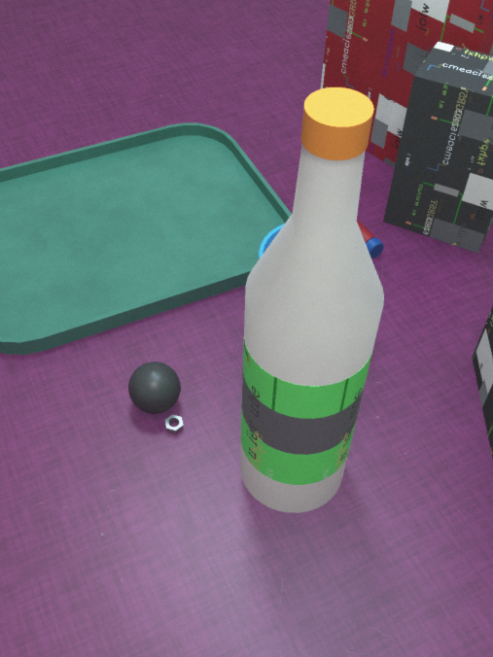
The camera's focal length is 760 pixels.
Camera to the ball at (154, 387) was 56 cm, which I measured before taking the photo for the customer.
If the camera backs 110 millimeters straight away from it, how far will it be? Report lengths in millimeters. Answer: 670 millimeters
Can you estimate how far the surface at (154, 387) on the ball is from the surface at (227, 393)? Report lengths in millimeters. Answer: about 68 millimeters
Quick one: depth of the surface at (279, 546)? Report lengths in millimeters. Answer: about 518 millimeters
